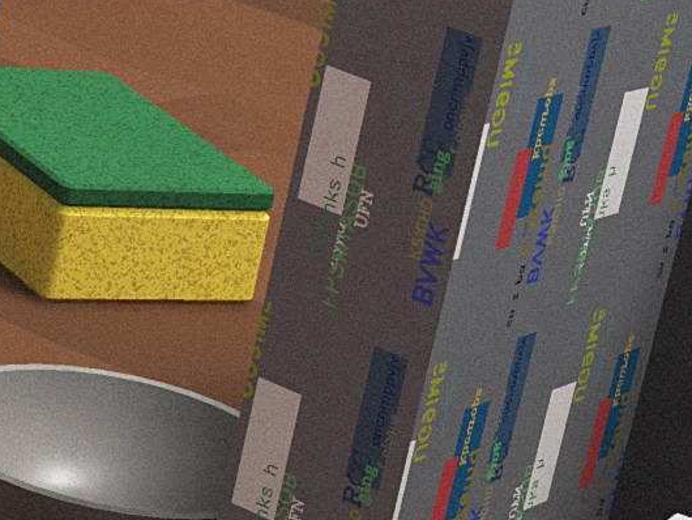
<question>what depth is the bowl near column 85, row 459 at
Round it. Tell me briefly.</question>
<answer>About 77 centimeters from the camera.</answer>
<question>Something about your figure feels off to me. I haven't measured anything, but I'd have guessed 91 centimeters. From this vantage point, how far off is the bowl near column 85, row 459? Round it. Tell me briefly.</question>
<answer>It's roughly 77 centimeters from the lens.</answer>
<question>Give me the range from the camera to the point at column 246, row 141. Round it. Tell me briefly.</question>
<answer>Estimated at 107 centimeters.</answer>
